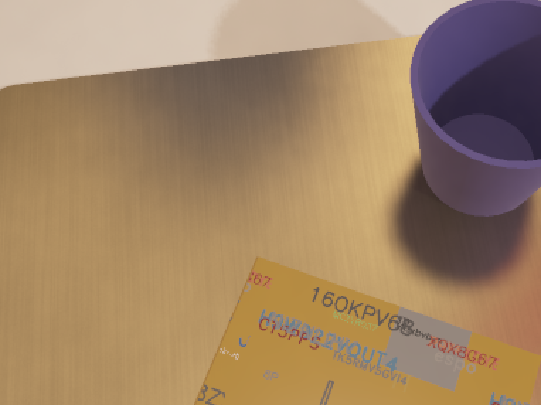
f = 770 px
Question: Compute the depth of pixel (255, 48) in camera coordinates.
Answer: 403 mm

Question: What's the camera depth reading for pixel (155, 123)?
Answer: 388 mm

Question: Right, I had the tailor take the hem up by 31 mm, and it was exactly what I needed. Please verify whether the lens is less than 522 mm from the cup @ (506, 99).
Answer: yep

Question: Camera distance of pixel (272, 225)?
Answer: 361 mm

